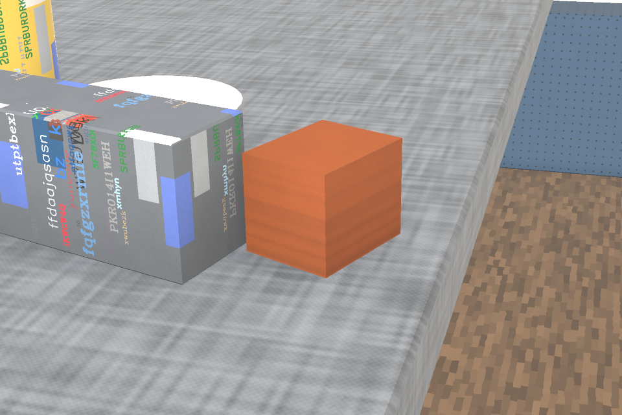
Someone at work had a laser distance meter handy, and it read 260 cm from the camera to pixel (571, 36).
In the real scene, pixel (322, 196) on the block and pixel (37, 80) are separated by 12 cm, point to point.
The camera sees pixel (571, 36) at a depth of 260 cm.
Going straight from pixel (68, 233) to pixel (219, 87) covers 13 cm.
